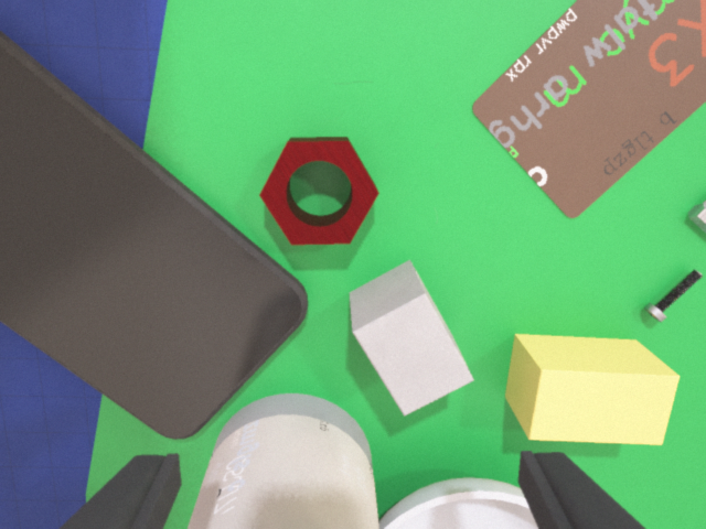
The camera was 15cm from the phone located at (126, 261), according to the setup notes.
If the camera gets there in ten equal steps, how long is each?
1.5cm

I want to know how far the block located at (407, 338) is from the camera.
about 13.5cm

